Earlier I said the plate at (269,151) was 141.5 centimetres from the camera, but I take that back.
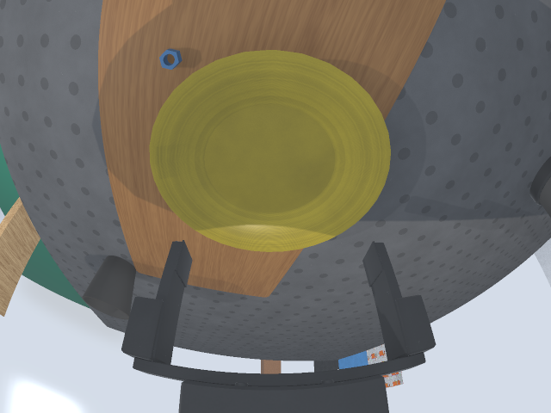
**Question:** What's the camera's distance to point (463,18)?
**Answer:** 9.2 centimetres

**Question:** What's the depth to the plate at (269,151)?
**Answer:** 17.8 centimetres

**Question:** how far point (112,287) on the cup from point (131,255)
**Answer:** 5.7 centimetres

